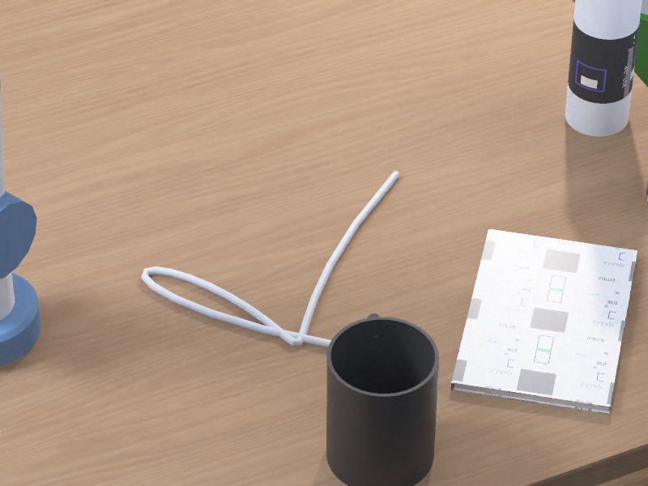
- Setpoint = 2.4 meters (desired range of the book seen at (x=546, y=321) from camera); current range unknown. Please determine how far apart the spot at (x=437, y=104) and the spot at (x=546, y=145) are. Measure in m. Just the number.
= 0.12
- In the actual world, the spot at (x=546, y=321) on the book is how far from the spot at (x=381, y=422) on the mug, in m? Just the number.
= 0.25
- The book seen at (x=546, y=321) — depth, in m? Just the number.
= 2.14
